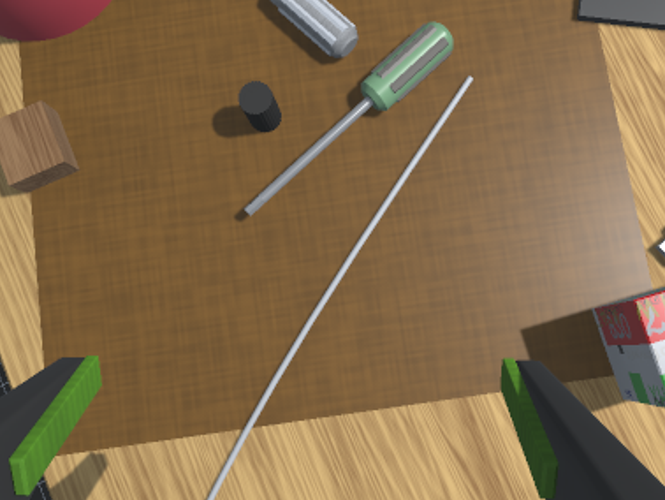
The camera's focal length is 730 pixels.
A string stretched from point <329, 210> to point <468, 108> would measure 3.5 in.
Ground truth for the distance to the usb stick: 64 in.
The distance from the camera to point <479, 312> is 14.1 in.
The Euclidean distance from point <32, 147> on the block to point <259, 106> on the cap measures 4.6 in.
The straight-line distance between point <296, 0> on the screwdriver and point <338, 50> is 1.3 in.
